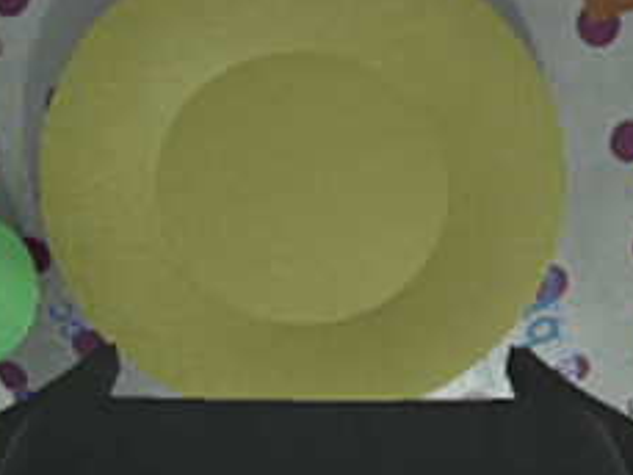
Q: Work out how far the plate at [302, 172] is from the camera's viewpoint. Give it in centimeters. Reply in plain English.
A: Around 23.9 cm.
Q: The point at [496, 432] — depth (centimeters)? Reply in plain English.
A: 7.5 cm or so.
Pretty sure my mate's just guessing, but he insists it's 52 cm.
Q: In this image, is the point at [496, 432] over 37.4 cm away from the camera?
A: Nope
